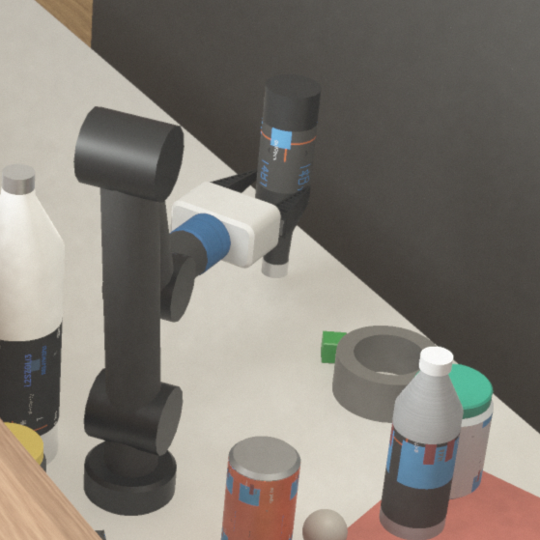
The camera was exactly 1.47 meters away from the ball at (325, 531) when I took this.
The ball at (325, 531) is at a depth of 1.47 meters.
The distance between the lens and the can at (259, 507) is 1.43 meters.
